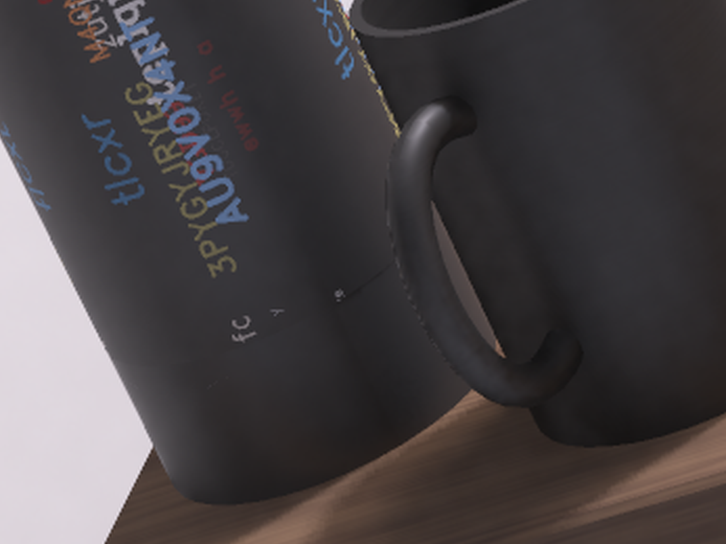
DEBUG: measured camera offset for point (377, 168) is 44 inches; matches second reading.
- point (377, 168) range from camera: 44 inches.
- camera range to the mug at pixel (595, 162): 41 inches.
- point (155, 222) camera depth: 43 inches.
